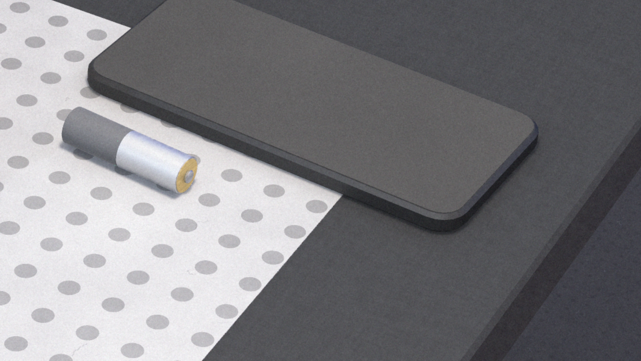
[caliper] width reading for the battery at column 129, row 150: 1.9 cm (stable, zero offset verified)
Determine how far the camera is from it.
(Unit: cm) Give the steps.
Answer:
Real size = 1.9 cm (your figure)
Endpoints: (121, 168), (137, 132)
Size in pixels = sqrt((137 - 121)^2 + (168 - 132)^2) = 39 px
Focal length: about 2800 px
Distance from the camera = focal length * real size / size in pixels = 2800 * 1.9 / 39 = 136.4 cm
